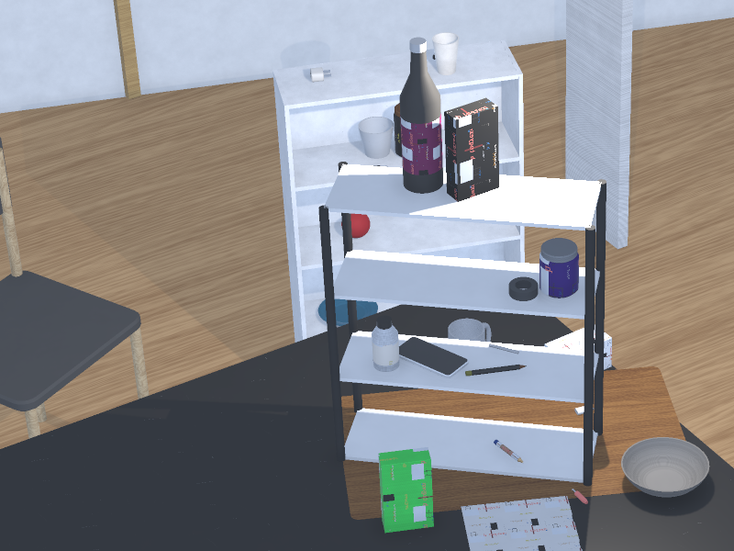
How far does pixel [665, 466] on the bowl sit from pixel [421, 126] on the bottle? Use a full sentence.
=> From pixel [421, 126] on the bottle to pixel [665, 466] on the bowl it is 87 centimeters.
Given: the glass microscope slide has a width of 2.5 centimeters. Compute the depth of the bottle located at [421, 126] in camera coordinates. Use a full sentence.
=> The z-distance from the camera to the bottle located at [421, 126] is 392 centimeters.
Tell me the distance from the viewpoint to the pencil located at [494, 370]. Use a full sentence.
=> The camera is separated from the pencil located at [494, 370] by 418 centimeters.
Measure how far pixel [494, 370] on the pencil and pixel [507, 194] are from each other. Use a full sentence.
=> Going straight from pixel [494, 370] on the pencil to pixel [507, 194] covers 39 centimeters.
